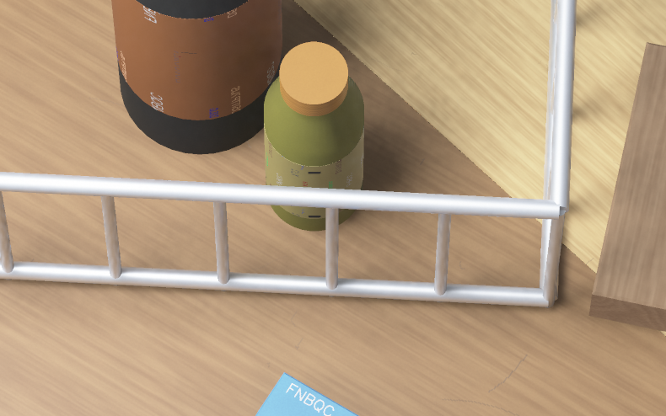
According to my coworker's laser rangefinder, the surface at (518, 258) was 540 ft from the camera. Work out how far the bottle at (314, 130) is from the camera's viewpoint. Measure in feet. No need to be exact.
7 ft
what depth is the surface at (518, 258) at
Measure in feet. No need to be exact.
It looks closer to 7 ft, so I'd double-check that 540 ft.
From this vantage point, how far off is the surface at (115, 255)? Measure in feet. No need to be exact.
7 ft
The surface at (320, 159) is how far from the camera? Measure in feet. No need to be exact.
7 ft
